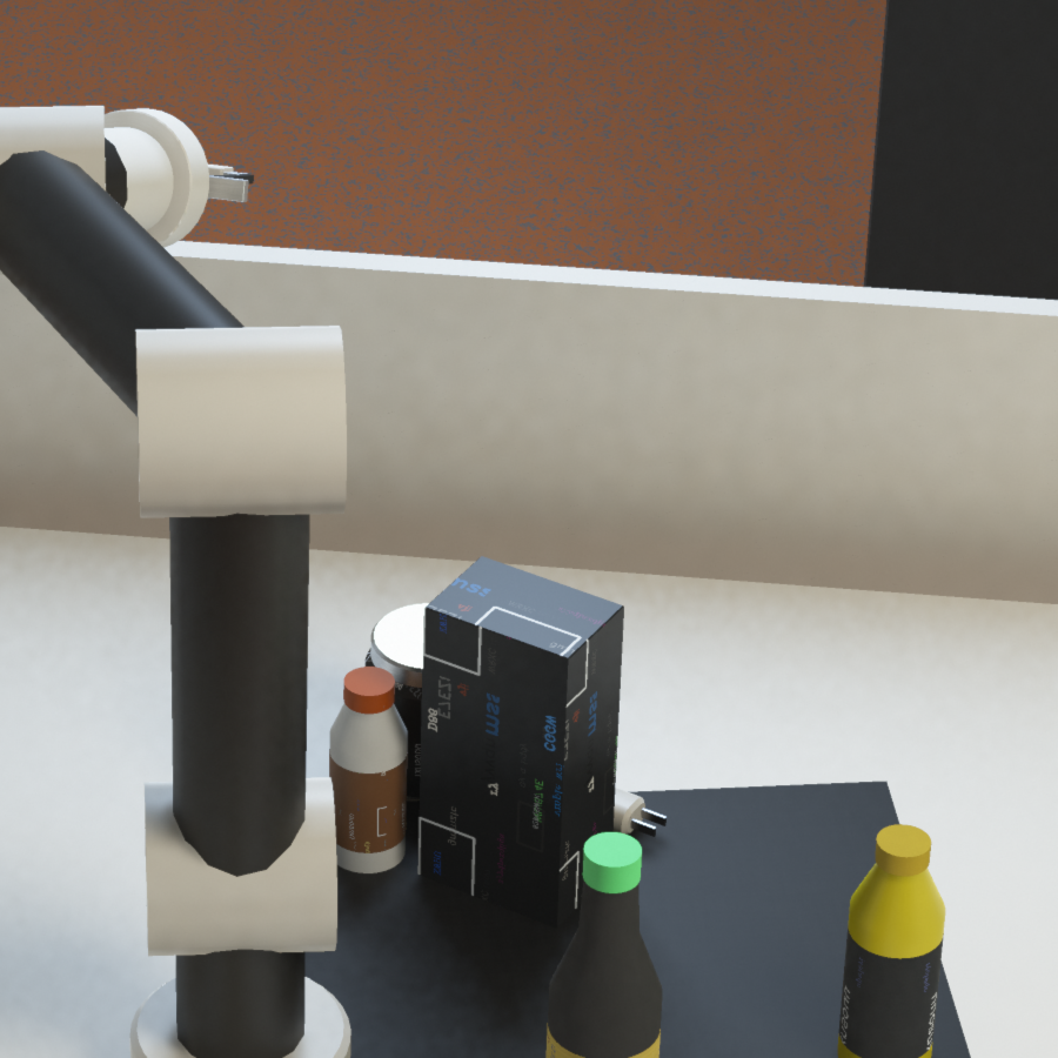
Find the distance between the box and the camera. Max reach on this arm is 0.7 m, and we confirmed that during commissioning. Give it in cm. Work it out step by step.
True size ≈ 11.4 cm
Endpoints: (420, 737), (616, 747)
Size in the image = sqrt((616 - 420)^2 + (747 - 737)^2) = 196 px
Focal length ≈ 4610 px
Distance from the camera = focal length * true size / size in the image = 4610 * 11.4 / 196 = 268.1 cm
